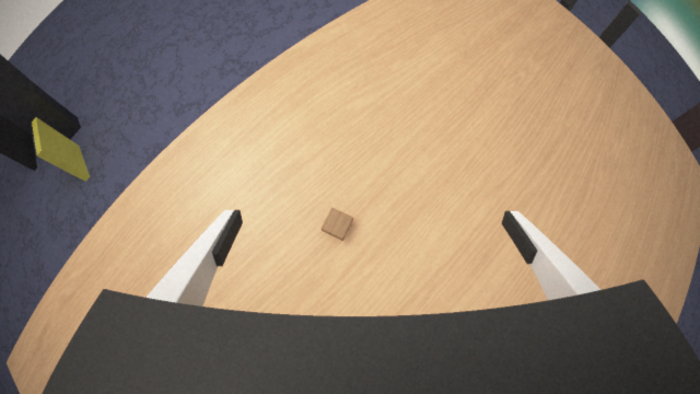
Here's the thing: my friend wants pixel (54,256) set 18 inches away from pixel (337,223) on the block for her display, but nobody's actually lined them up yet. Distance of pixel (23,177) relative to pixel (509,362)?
Approx. 110.1 inches.
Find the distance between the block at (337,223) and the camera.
Approx. 13.8 inches.
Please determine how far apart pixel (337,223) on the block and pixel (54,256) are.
Approx. 78.3 inches.
